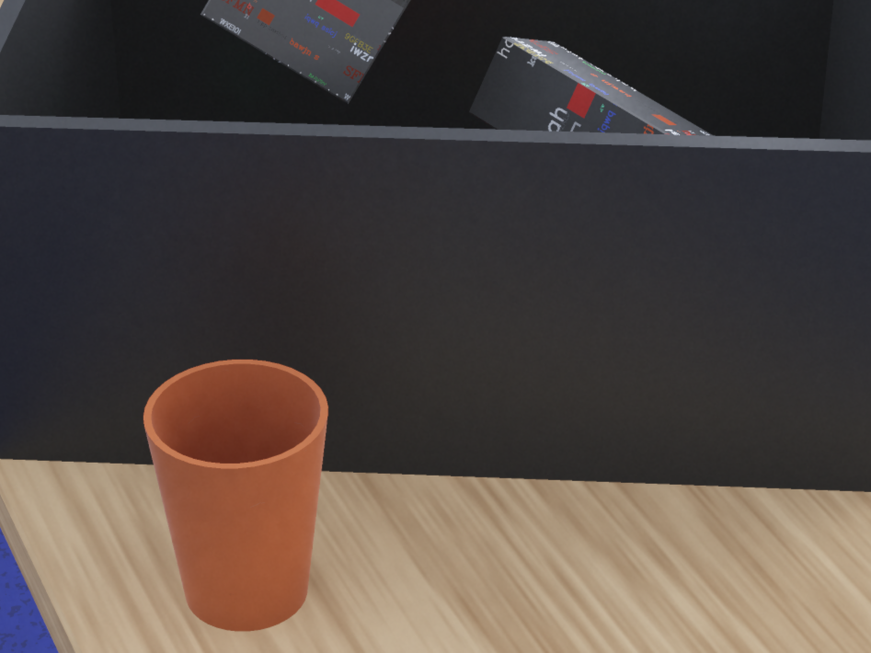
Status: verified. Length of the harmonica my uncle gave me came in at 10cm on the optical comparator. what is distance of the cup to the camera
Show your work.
Physical span: about 10.8 cm
Endpoints: (212, 625), (241, 359)
Apparent span = sqrt((241 - 212)^2 + (625 - 359)^2) = 268 px
Focal length: about 2280 px
Depth = focal length * physical span / apparent span = 2280 * 10.8 / 268 = 91.9 cm
